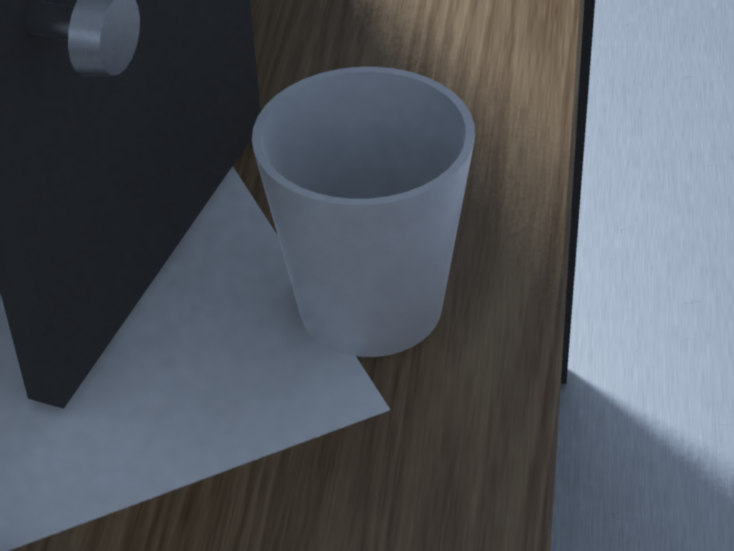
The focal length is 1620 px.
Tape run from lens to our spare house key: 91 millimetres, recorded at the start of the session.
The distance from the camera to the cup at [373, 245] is 519 millimetres.
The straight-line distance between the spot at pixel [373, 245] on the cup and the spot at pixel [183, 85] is 109 millimetres.
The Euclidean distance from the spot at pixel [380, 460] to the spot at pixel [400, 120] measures 119 millimetres.
